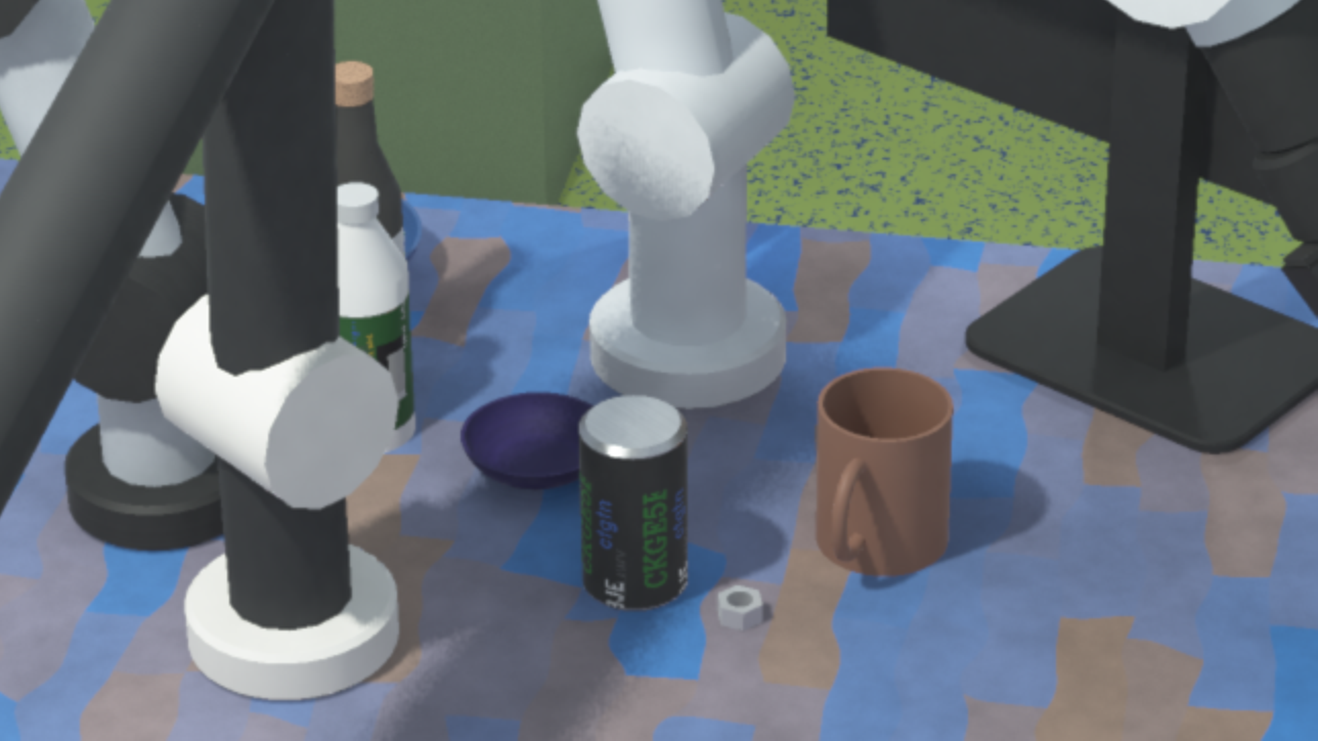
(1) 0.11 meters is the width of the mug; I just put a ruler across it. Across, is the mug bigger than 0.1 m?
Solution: yes
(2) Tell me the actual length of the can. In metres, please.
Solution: 0.18 m.
